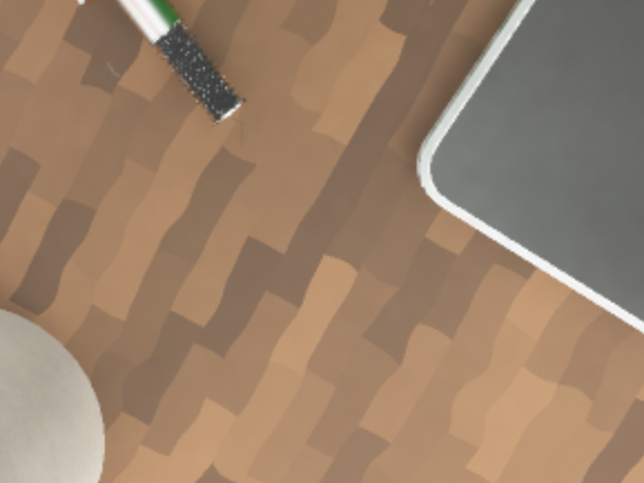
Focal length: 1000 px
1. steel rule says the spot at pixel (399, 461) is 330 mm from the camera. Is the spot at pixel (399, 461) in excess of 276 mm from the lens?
yes
